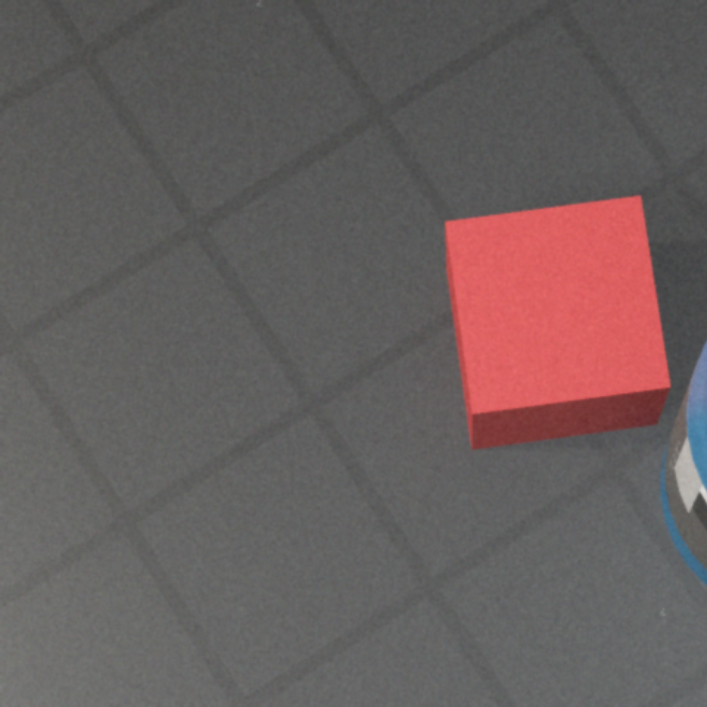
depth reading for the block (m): 0.553
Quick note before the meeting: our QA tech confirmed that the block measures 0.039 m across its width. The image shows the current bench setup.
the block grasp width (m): 0.039
